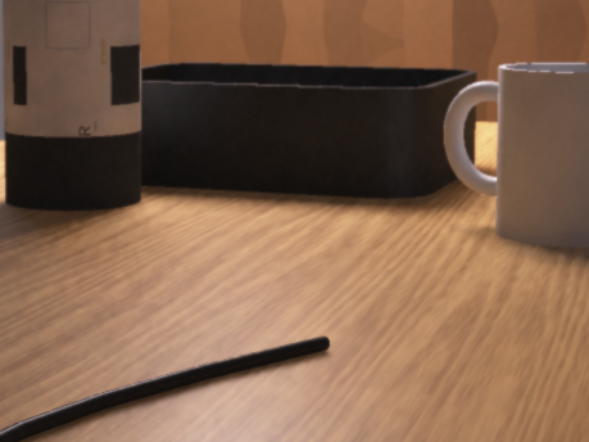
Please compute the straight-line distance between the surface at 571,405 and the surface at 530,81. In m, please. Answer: 0.296
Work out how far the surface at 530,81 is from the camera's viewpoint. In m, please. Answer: 0.771
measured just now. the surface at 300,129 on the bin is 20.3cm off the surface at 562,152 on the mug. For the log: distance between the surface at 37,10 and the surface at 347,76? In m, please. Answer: 0.301
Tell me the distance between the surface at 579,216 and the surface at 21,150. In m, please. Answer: 0.3
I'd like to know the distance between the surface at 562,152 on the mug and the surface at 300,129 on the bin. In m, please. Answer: 0.203
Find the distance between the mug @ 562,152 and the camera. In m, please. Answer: 0.768
